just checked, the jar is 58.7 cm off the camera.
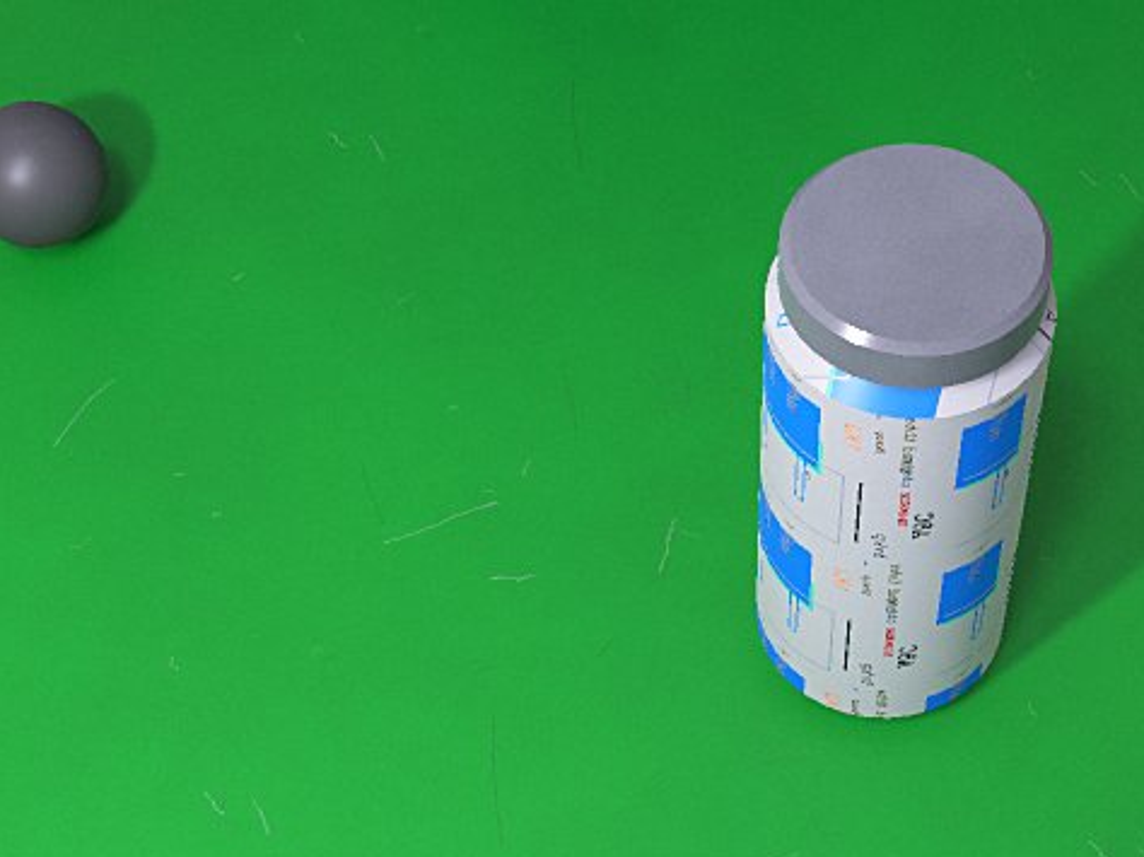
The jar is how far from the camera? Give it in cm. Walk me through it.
Distance = 58.7 cm (as stated)
There's nothing to calculate: the depth is 58.7 cm.
